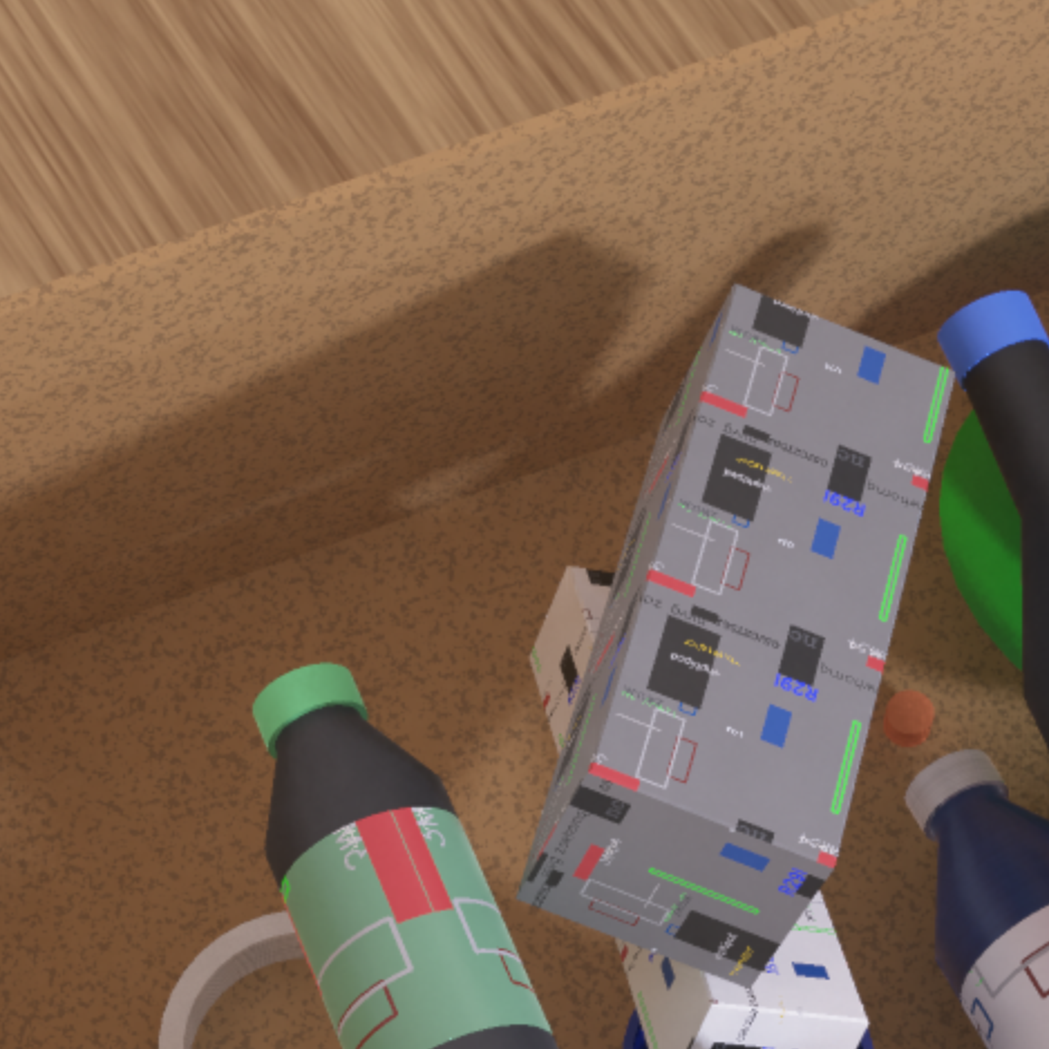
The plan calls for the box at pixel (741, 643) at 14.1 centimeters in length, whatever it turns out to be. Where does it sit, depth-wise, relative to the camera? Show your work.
Physical size ≈ 19.5 cm
Opposite edges: (653, 952), (844, 327)
Size in pixels = √((844 − 653)² + (952 − 327)²) = 654 px
Focal length ≈ 3830 px
Depth = focal length × physical size ÷ size in pixels = 3830 × 19.5 ÷ 654 = 114.2 cm
